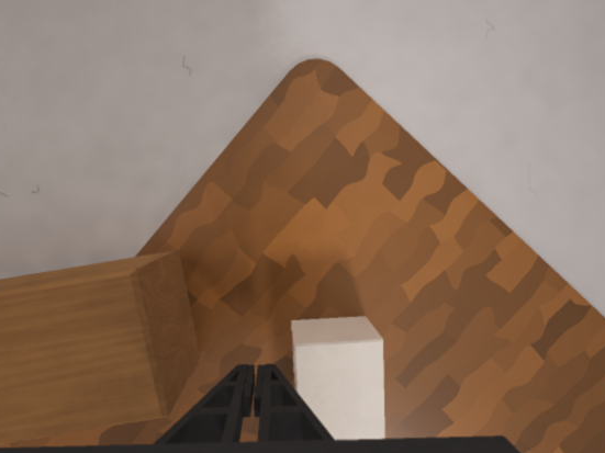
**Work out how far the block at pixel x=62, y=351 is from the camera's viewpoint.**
82 mm

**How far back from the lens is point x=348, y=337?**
109 mm

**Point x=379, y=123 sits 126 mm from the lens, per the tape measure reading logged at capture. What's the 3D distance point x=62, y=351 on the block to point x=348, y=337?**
91 mm

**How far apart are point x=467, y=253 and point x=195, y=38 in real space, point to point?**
141 mm

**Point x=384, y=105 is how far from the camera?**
127 mm

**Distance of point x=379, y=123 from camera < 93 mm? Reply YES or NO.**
NO

